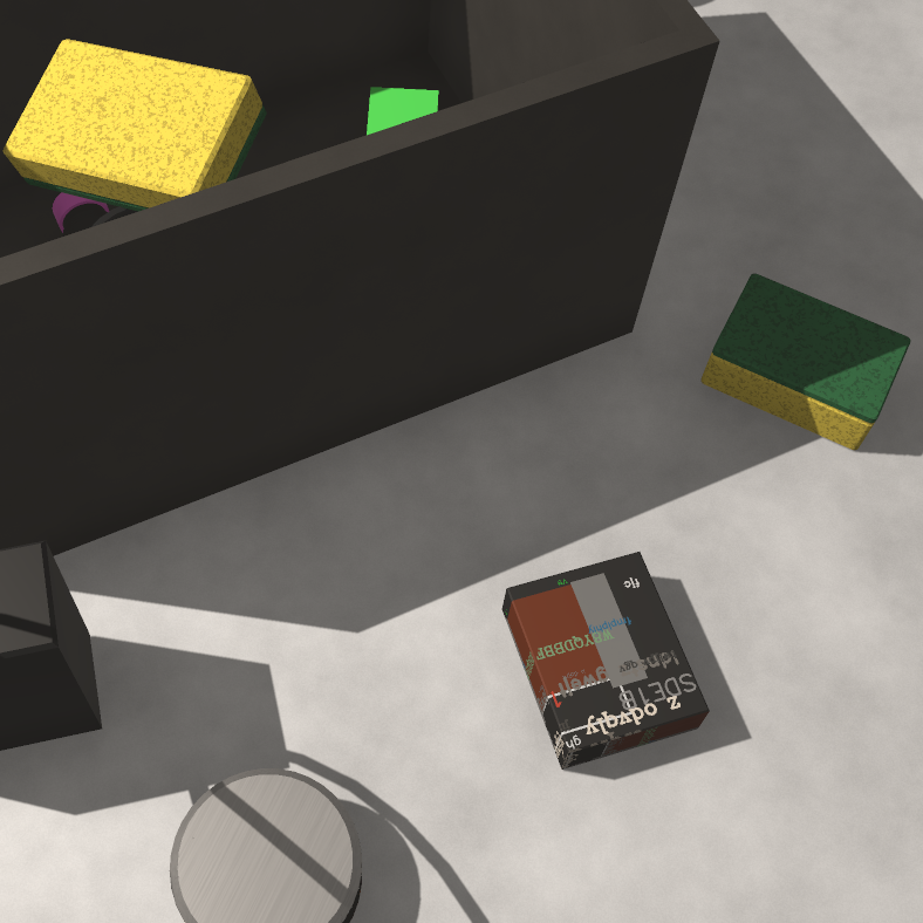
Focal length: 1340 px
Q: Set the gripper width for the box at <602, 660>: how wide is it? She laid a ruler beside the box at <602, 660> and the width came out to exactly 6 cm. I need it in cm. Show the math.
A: Real size ~ 6.0 cm (given)
Answer: 6.0 cm
